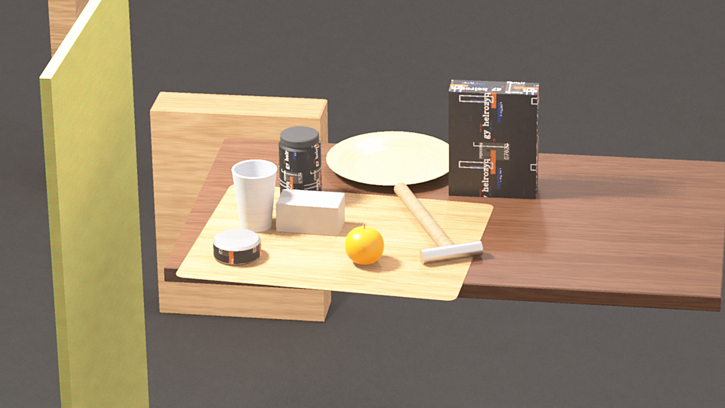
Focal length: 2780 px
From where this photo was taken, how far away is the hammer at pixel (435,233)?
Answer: 16.3 ft.
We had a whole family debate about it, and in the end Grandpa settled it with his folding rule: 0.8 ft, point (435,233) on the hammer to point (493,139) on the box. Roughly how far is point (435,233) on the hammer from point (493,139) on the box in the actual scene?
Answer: 0.8 ft.
